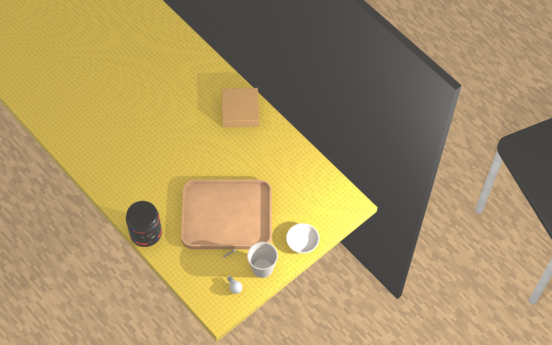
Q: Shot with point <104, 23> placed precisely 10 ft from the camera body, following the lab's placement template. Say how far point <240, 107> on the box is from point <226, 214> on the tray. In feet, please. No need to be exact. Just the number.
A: 1
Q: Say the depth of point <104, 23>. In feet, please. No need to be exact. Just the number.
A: 10
